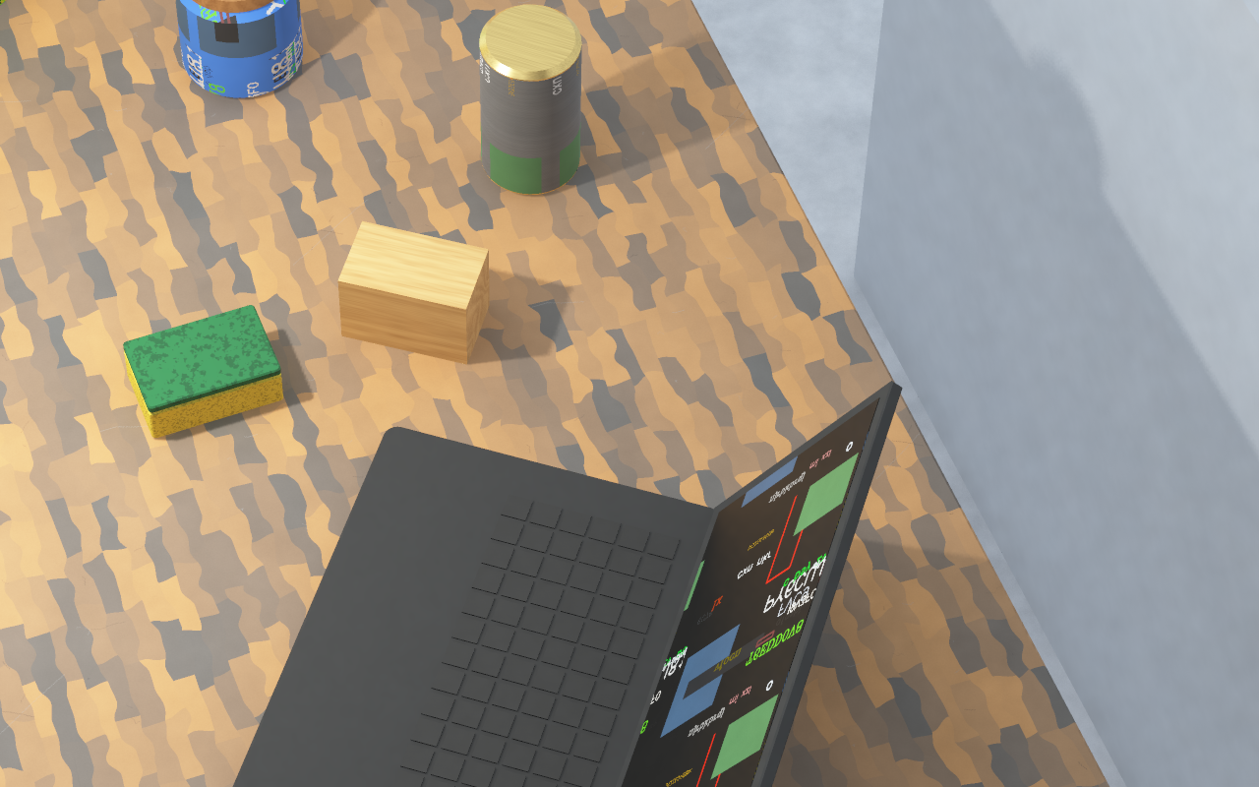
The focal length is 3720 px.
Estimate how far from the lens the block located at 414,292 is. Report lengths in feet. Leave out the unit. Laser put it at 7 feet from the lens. 7
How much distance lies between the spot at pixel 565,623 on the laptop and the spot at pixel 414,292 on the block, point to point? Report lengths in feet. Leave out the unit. 0.7
